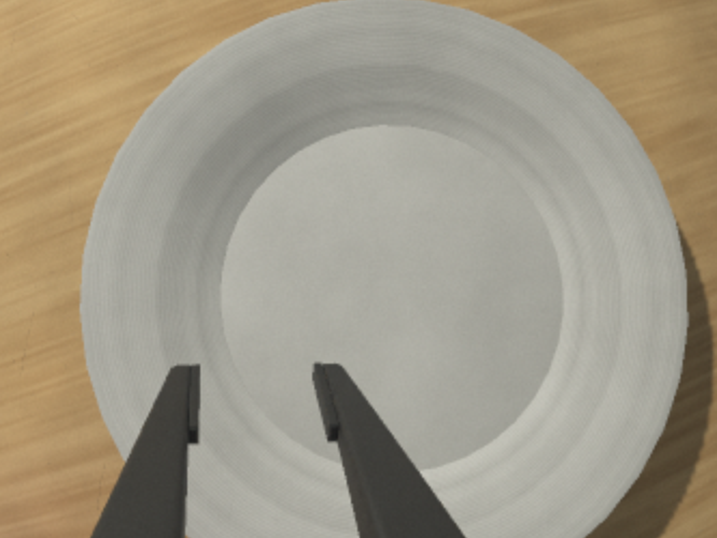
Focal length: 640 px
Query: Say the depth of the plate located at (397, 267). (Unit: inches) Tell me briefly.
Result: About 8.4 in from the camera.
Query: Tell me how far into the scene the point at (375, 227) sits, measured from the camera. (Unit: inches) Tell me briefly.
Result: Maybe 8.5 in.
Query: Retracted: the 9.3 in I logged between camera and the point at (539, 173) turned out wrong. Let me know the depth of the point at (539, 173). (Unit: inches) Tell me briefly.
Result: Estimated at 8.7 in.
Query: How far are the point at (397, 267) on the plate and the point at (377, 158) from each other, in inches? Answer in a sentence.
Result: I'd say 1.5 in.
